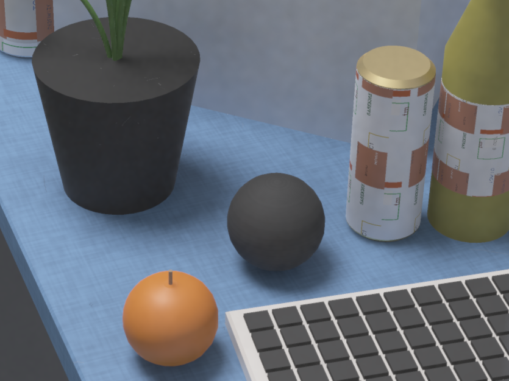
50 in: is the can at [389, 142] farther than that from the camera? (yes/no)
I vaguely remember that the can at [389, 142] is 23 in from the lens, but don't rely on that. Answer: no
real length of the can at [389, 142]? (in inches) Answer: ~6 in
